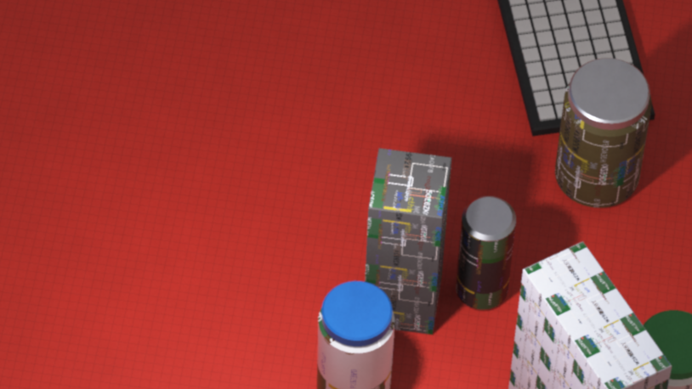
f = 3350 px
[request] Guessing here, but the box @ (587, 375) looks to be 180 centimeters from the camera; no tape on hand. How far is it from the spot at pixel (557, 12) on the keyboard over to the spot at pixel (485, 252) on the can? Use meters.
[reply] I get 0.39 metres.
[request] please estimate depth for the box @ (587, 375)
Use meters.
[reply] 3.1 metres from the camera.
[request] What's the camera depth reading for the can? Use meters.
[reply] Looks like 3.28 metres.
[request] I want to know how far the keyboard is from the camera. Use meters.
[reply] The camera is 3.56 metres from the keyboard.
